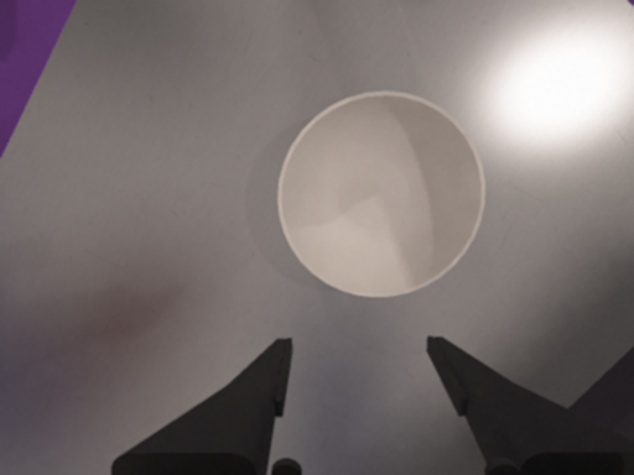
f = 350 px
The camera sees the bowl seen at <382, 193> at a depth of 32 centimeters.
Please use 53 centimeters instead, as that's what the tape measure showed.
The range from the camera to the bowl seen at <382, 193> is 53 centimeters.
